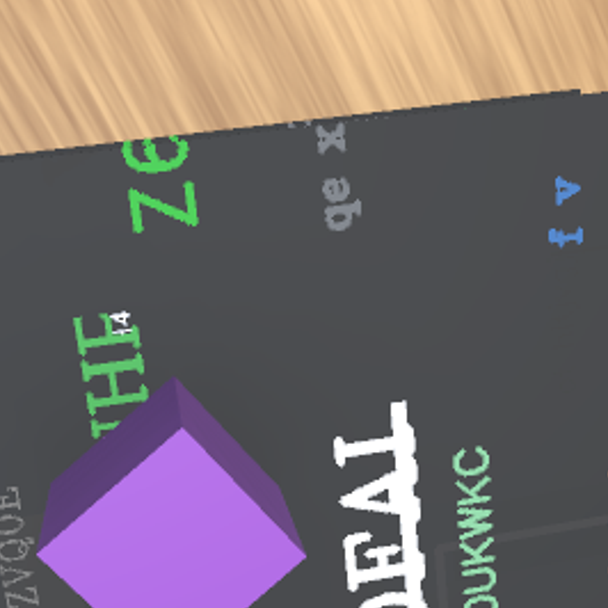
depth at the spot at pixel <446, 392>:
17.8 centimeters
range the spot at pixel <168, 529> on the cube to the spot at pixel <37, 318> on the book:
4.3 centimeters
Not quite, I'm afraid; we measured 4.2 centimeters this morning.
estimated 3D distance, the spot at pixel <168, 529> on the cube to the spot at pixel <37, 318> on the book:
4.2 centimeters
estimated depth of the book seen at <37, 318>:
15.8 centimeters
